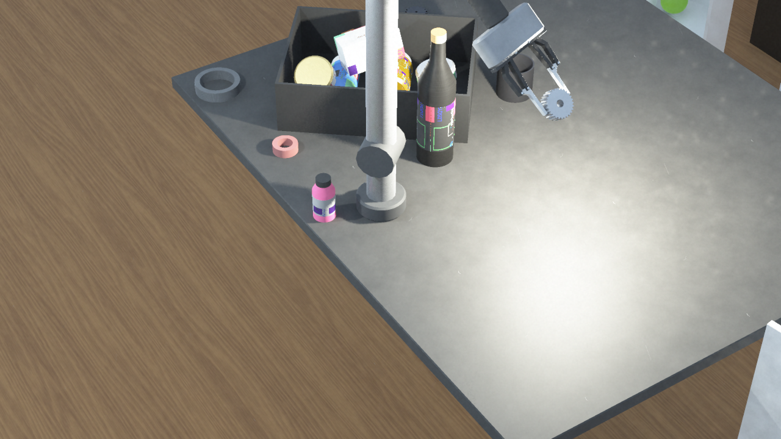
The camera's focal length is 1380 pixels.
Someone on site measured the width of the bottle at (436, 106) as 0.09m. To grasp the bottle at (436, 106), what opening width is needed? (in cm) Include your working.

Real span ≈ 9.0 cm (given)
No estimate is needed, so the answer is 9.0 cm.
